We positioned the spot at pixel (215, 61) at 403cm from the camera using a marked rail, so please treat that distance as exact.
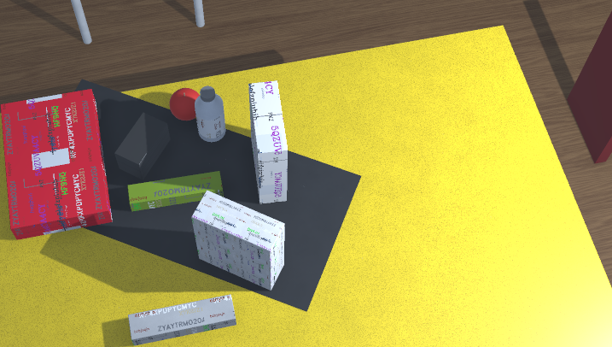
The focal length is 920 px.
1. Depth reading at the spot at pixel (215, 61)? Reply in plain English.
The depth of the spot at pixel (215, 61) is 403cm.
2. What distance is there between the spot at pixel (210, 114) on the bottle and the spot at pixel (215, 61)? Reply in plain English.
In the real scene, the spot at pixel (210, 114) on the bottle and the spot at pixel (215, 61) are separated by 162cm, point to point.
